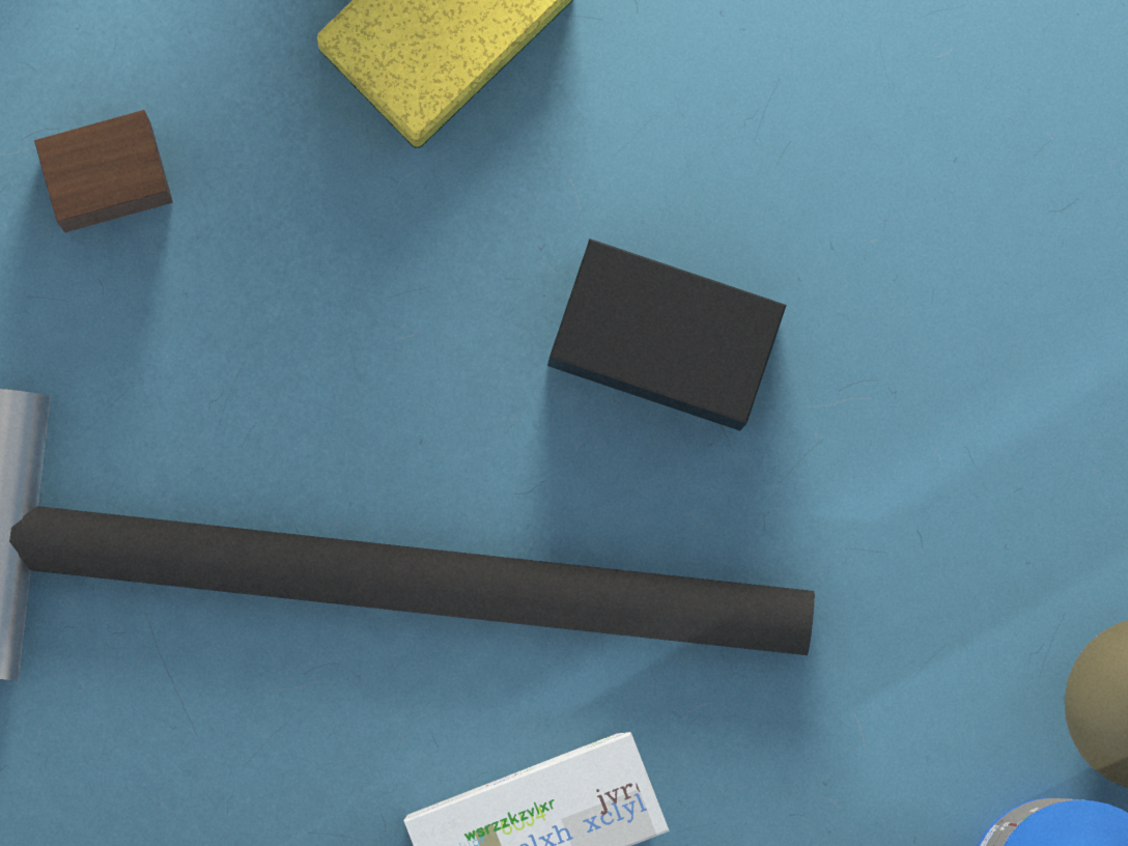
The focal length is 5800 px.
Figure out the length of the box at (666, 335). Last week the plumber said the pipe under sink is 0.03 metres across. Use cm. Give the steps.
Distance from the camera ~ 218.6 cm
Edges: (568, 302), (764, 368)
Apparent size = sqrt((764 - 568)**2 + (368 - 302)**2) = 207 px
True size = distance from the camera * apparent size / focal length = 218.6 * 207 / 5800 = 7.8 cm
